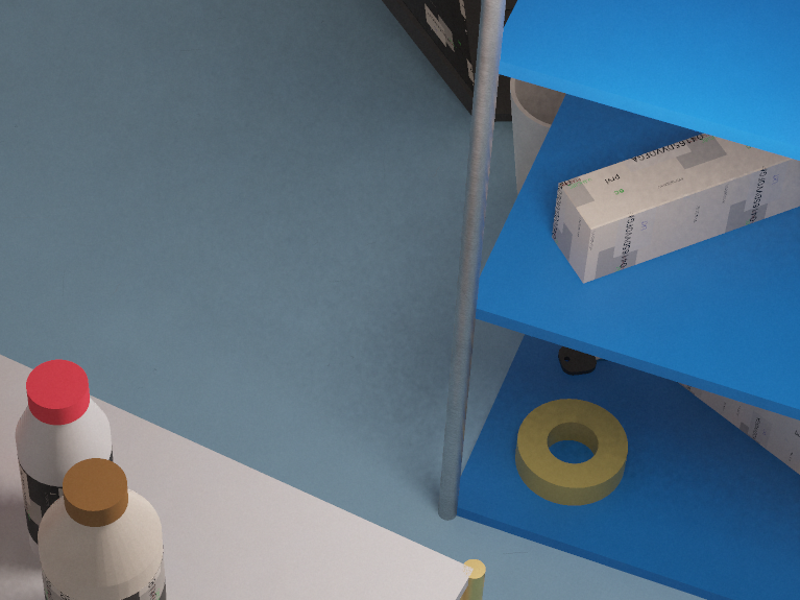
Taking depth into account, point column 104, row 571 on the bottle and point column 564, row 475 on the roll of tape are 18 inches apart.
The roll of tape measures 3 inches across.
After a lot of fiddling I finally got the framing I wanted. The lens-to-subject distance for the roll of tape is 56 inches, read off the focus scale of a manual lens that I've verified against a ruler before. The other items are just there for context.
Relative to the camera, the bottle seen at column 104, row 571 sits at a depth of 42 inches.
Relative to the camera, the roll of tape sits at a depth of 56 inches.
